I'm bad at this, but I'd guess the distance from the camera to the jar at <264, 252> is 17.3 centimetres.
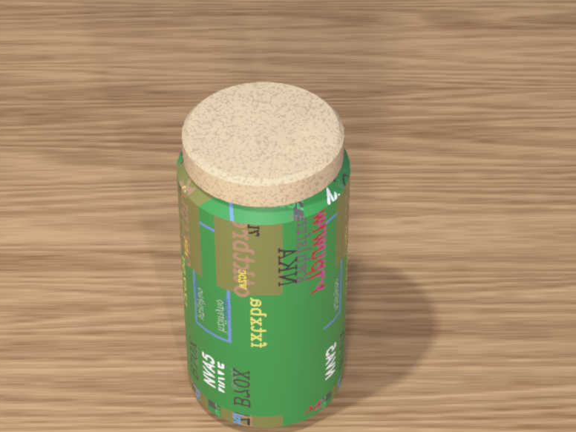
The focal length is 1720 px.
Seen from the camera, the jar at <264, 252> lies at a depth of 69.4 centimetres.
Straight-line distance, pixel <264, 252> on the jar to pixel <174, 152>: 23.3 centimetres.
